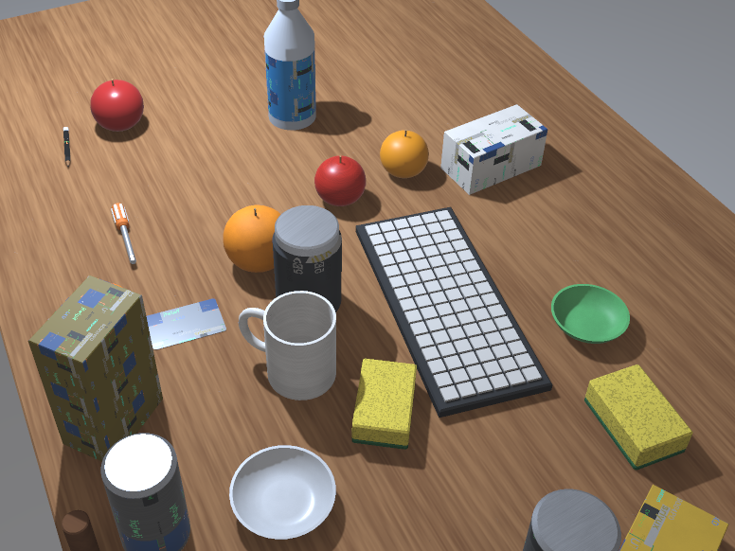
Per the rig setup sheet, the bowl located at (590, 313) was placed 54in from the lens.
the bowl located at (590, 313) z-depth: 54in
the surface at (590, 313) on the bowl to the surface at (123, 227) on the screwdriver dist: 28.4in
